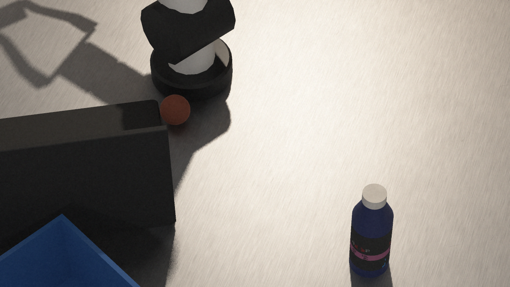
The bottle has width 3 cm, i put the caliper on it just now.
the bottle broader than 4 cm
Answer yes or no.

no

